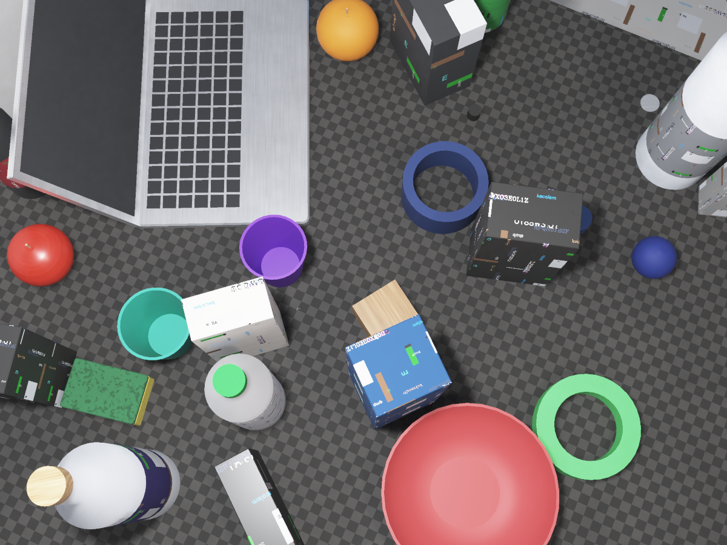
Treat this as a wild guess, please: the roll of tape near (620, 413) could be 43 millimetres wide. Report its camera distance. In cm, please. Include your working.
Actual size ≈ 11.1 cm
Opposite edges: (547, 450), (632, 401)
Size in the image = √((632 - 547)² + (450 - 401)²) = 98 px
Focal length ≈ 830 px
Depth = focal length × actual size / size in the image = 830 × 11.1 / 98 = 94.0 cm
